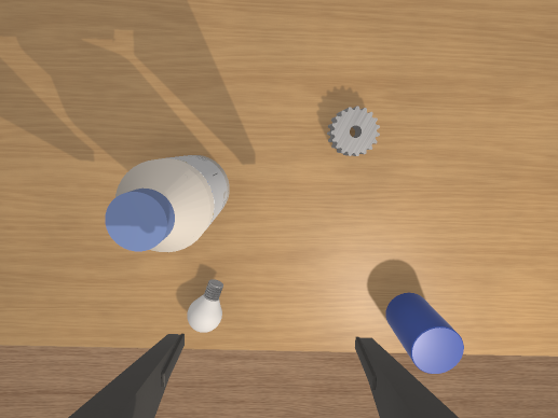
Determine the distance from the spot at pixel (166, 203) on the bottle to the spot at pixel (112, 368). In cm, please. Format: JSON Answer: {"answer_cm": 135.4}
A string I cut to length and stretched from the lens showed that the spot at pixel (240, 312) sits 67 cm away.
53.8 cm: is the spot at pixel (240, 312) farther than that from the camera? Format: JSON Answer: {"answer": true}
